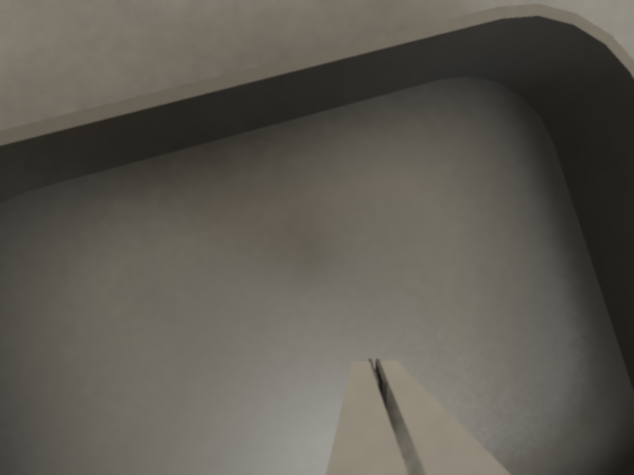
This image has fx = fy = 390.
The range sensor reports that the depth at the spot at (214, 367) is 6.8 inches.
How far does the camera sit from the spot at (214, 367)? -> 6.8 inches
